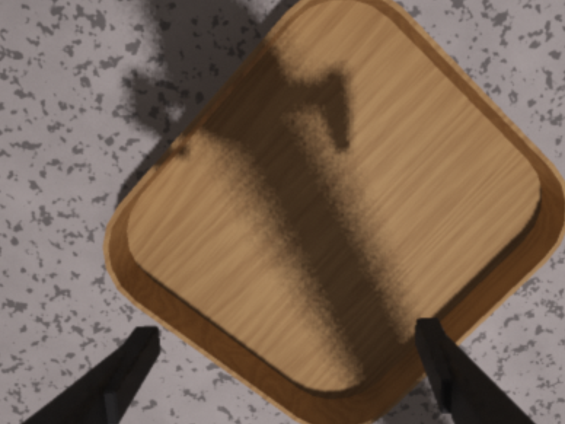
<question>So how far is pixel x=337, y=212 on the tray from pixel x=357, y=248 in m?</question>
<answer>Around 0.025 m.</answer>
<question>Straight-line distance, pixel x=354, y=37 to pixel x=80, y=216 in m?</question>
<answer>0.176 m</answer>
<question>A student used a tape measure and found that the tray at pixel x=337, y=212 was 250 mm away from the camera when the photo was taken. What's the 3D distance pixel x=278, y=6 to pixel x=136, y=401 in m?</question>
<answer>0.267 m</answer>
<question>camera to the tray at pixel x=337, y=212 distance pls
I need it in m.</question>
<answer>That's given as 0.25 m.</answer>
